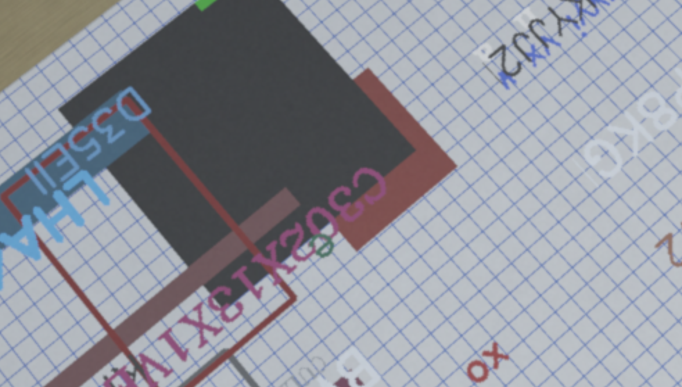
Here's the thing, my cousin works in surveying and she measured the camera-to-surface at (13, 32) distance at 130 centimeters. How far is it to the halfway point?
That would be 65 centimeters.
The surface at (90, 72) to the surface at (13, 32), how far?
Straight line: 98.3 centimeters.
